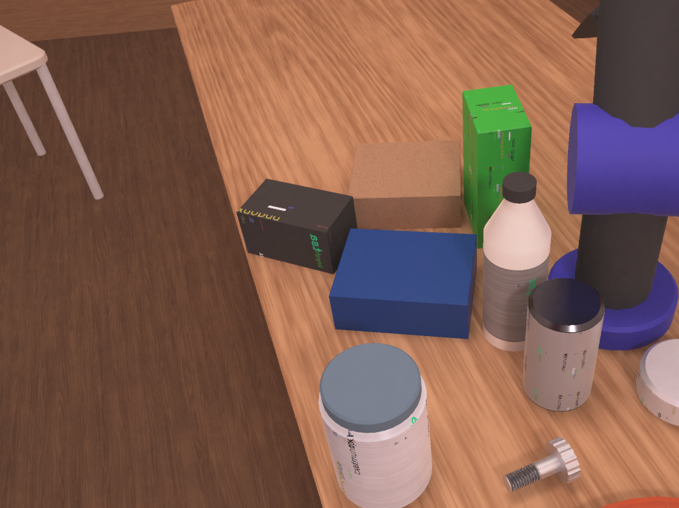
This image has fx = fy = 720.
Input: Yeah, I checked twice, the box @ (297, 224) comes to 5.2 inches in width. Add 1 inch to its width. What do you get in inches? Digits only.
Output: 6.2
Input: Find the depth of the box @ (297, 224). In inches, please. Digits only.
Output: 32.6
